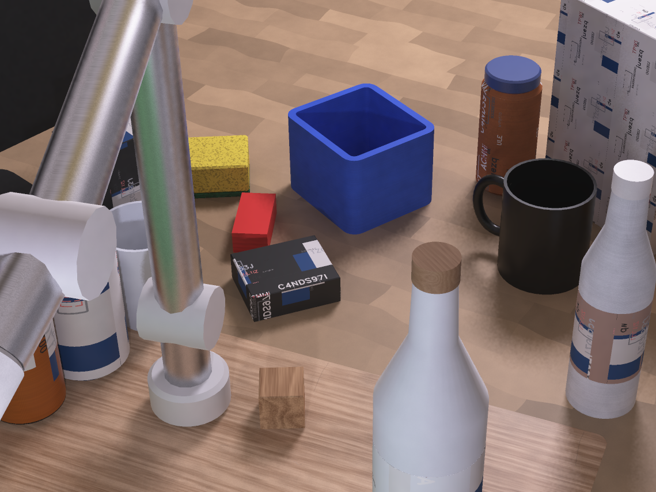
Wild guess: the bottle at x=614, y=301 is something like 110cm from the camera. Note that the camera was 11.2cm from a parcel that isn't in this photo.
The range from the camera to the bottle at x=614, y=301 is 101.3cm.
